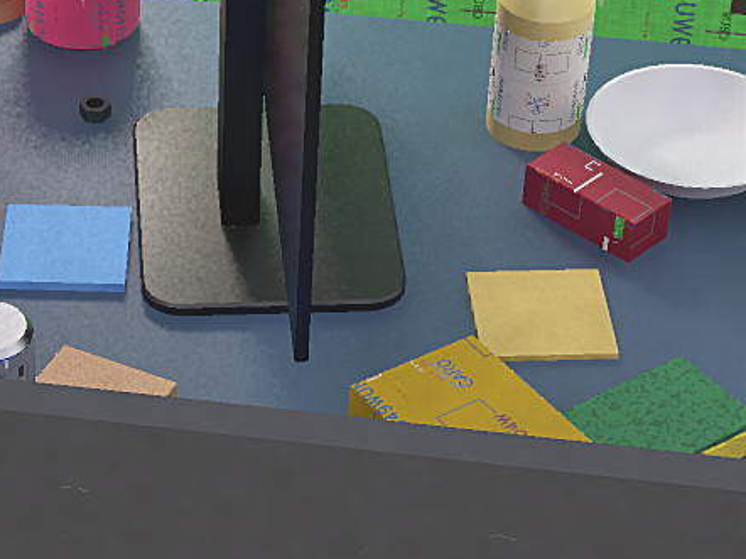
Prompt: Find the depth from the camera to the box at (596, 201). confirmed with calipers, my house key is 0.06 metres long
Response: 1.82 metres.

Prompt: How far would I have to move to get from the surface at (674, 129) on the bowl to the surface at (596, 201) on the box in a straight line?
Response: 0.14 metres.

